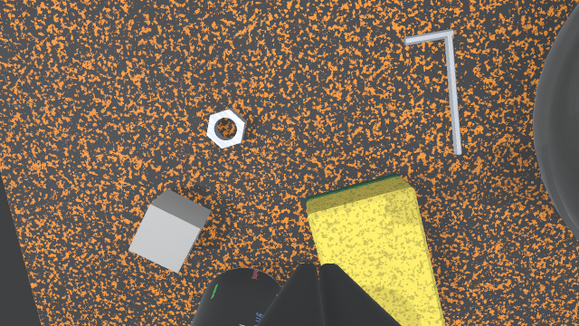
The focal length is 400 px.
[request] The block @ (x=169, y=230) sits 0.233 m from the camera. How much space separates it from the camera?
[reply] 0.233 m
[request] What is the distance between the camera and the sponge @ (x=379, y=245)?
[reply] 0.23 m
